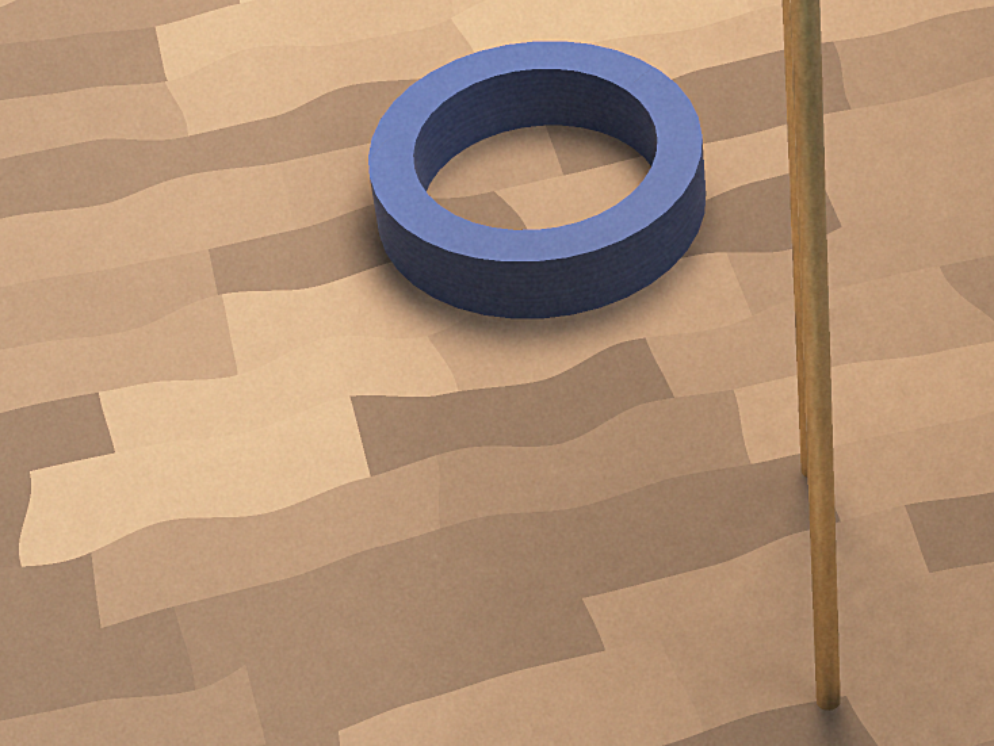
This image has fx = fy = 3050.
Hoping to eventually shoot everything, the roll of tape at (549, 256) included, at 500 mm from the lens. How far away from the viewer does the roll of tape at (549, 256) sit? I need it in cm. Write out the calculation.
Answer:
Physical size ≈ 10.2 cm
Edge pixels: (373, 199), (703, 160)
Size in pixels = sqrt((703 - 373)^2 + (199 - 160)^2) = 332 px
Depth = focal length * physical size / size in pixels = 3050 * 10.2 / 332 = 93.7 cm
